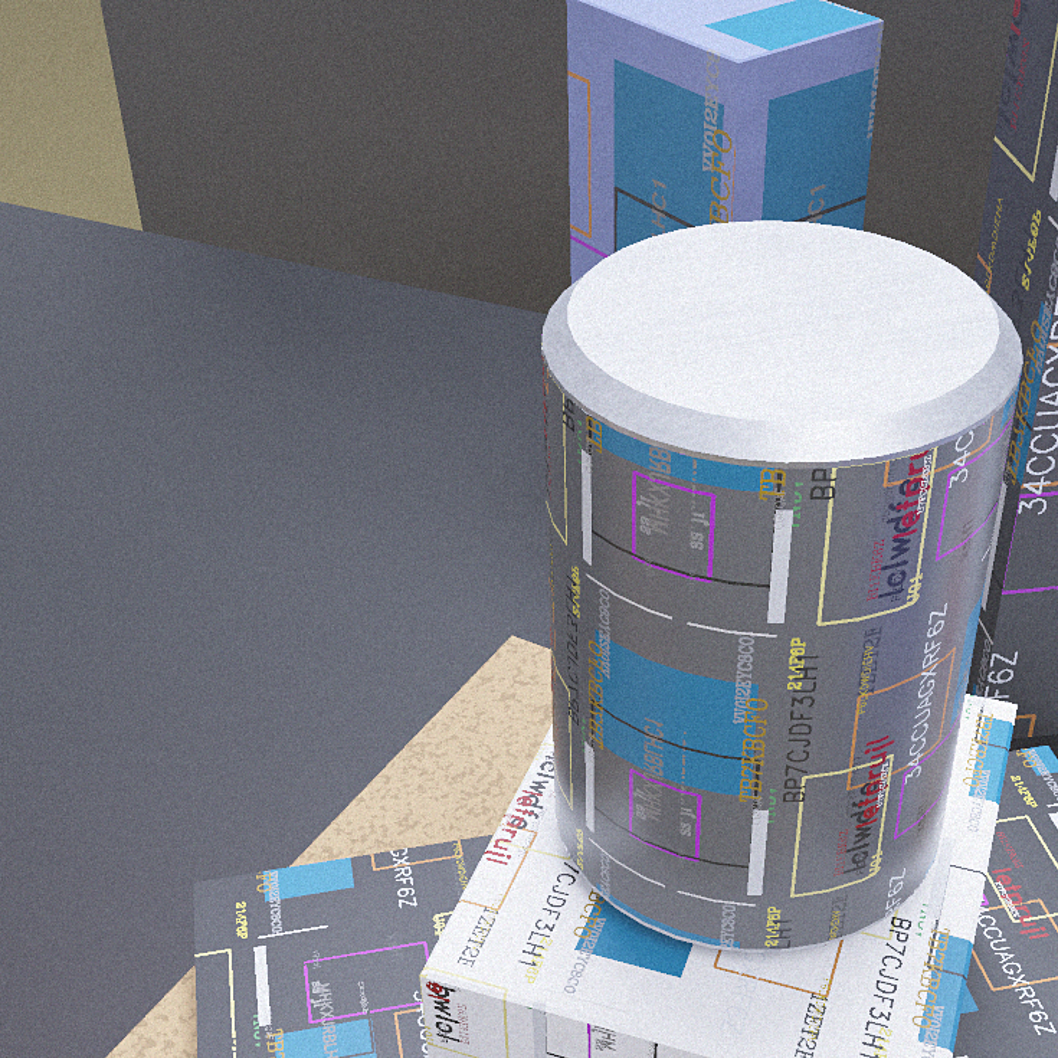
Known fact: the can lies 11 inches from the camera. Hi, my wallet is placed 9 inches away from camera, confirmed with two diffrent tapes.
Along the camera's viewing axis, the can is 11 inches out.
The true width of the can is 3 inches.
